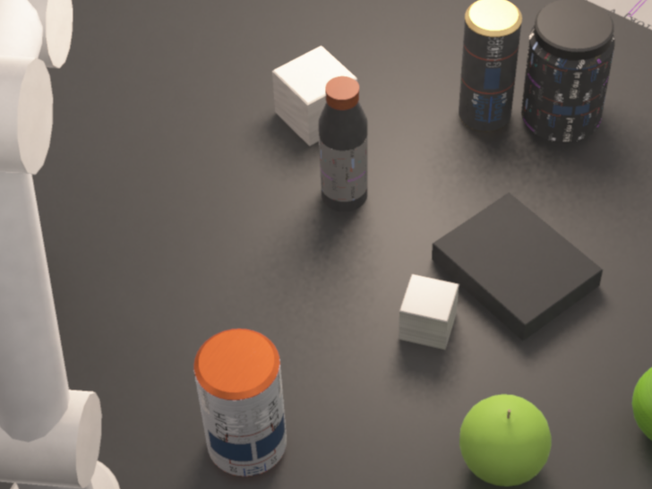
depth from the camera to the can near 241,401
104.1 cm
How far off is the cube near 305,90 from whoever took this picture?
133.2 cm
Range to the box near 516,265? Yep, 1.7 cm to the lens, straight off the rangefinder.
It looks closer to 123.3 cm, so I'd double-check that 1.7 cm.
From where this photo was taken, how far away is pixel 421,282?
120.1 cm
